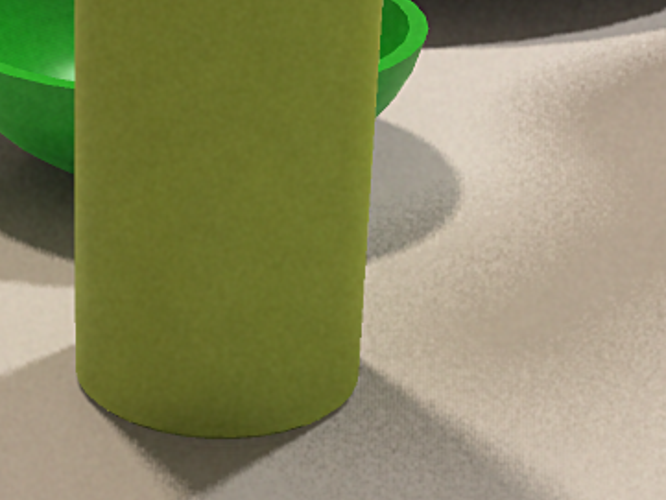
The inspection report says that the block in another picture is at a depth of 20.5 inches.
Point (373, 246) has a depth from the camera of 11.1 inches.
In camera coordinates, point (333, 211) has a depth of 8.7 inches.
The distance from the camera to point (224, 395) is 8.8 inches.
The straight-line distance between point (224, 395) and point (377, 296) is 1.9 inches.
